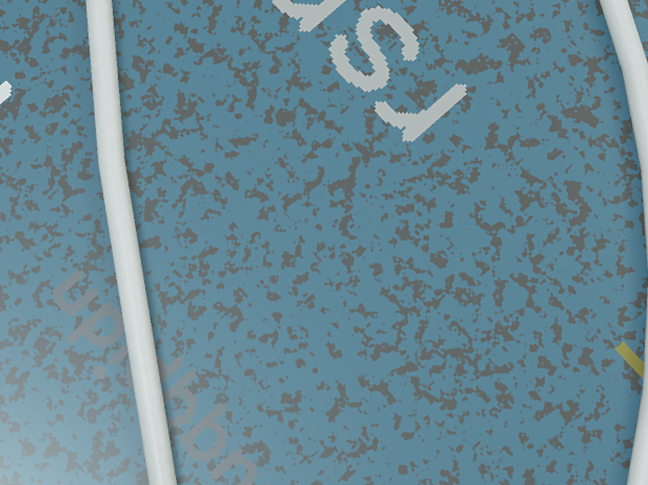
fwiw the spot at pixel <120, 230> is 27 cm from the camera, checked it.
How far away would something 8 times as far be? 216 cm
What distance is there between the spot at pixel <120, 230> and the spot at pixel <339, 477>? 6.4 cm
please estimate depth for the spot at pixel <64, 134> 27.8 cm
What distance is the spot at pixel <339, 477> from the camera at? 26.9 cm
